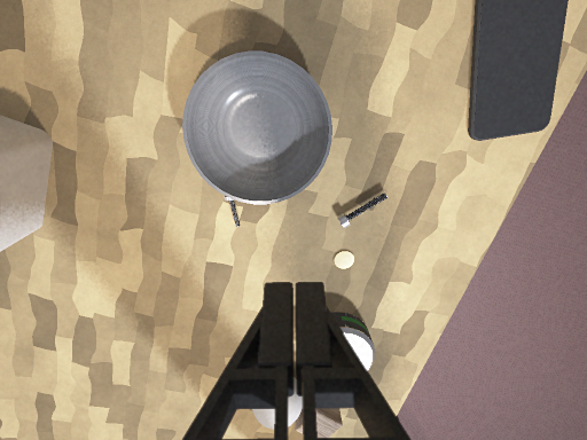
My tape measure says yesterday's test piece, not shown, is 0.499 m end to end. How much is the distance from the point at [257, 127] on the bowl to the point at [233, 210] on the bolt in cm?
8.3

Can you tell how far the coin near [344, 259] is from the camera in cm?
35.8

